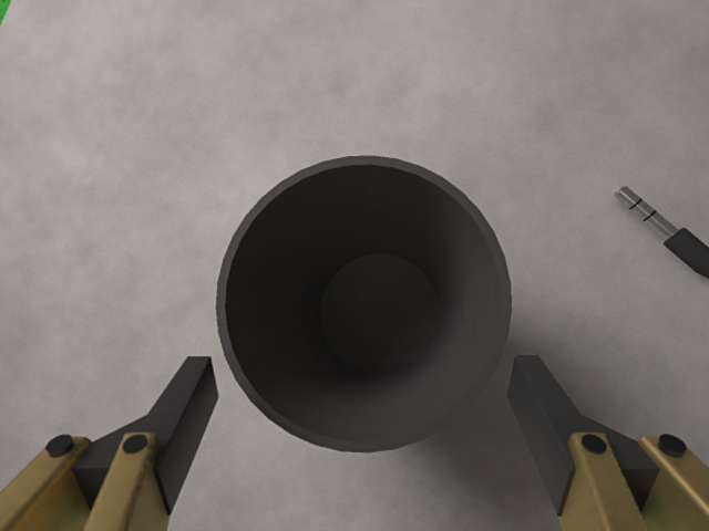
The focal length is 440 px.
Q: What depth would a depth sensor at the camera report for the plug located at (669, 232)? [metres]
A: 0.188 m
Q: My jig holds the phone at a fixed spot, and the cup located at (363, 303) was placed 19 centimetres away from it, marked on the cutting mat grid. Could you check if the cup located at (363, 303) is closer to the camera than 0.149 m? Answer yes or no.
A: No
